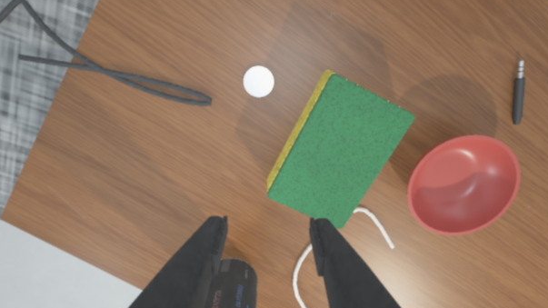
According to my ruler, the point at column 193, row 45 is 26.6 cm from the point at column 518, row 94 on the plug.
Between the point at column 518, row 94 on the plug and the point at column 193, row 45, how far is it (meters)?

0.266 meters, as you mentioned.

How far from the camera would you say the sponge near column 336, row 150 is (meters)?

It's 0.253 meters away.

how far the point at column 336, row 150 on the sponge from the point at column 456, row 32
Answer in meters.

I get 0.132 meters.

